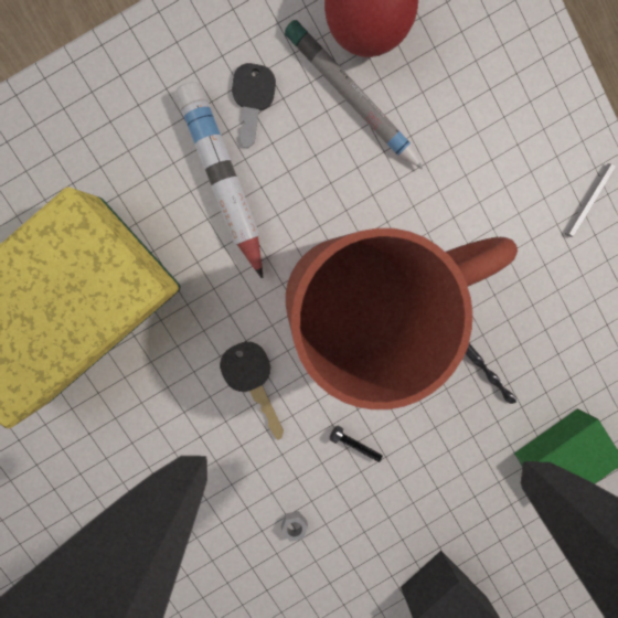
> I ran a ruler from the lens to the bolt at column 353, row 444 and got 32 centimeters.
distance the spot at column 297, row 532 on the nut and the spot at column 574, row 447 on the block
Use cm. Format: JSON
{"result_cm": 19}
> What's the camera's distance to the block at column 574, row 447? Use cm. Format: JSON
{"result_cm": 32}
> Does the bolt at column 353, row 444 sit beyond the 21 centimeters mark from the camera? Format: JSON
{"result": true}
